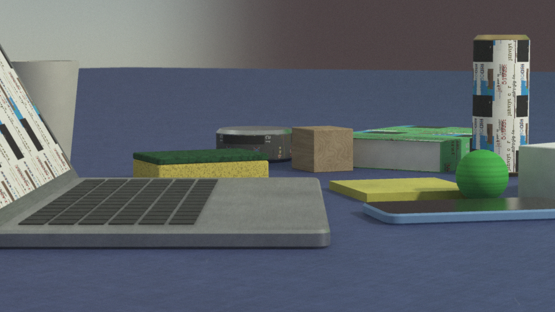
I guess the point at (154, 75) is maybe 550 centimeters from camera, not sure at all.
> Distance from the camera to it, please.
530.3 centimeters
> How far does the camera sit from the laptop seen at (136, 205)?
88.1 centimeters
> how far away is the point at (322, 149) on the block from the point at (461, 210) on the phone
36 centimeters
